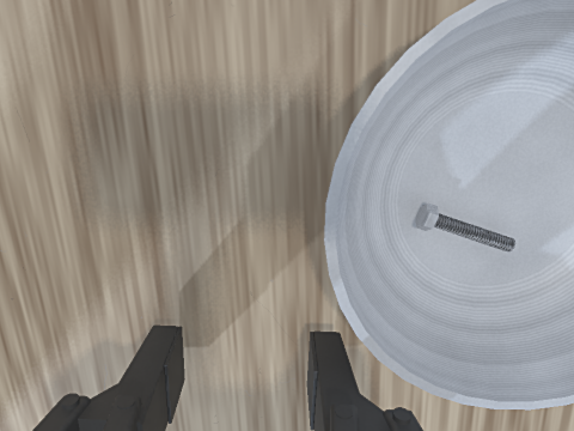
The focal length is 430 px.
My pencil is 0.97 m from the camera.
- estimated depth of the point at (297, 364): 0.17 m.
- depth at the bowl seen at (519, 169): 0.14 m.
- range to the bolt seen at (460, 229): 0.14 m.
